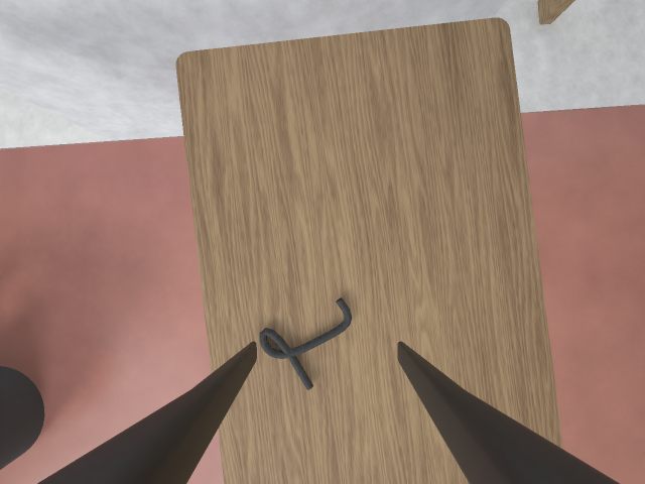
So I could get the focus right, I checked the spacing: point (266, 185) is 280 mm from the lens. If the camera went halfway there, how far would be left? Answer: 140 mm
